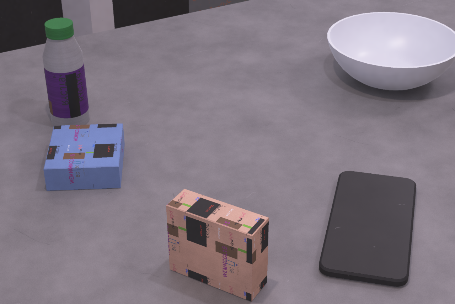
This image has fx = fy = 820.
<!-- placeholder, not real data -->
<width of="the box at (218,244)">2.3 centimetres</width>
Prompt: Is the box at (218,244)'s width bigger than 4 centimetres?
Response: yes

